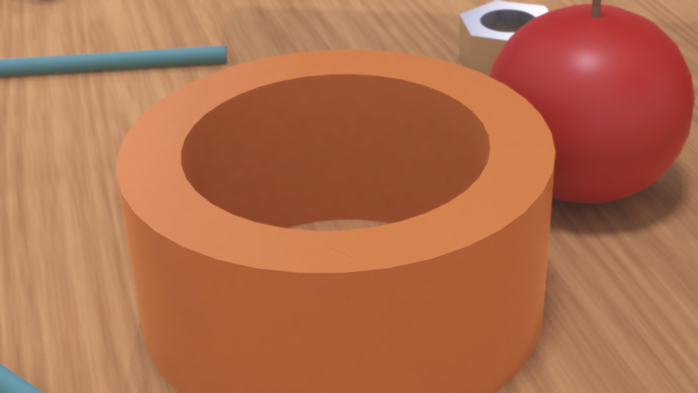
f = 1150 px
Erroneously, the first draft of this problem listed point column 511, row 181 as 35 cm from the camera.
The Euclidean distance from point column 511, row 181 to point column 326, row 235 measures 4.7 cm.
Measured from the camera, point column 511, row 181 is 26.7 cm away.
